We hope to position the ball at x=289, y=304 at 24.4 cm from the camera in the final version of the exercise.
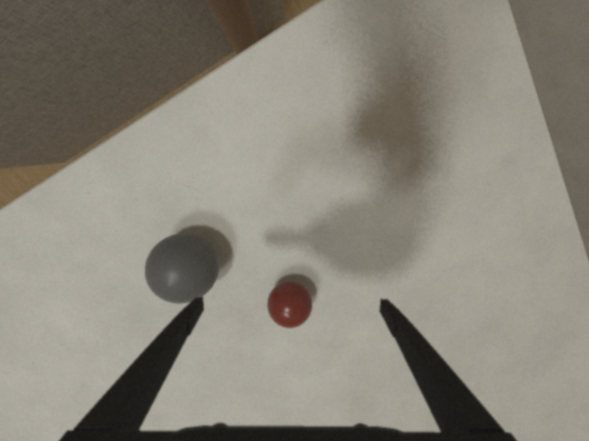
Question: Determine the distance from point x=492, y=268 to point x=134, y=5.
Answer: 76.7 cm.

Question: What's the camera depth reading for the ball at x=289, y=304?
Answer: 22.9 cm.

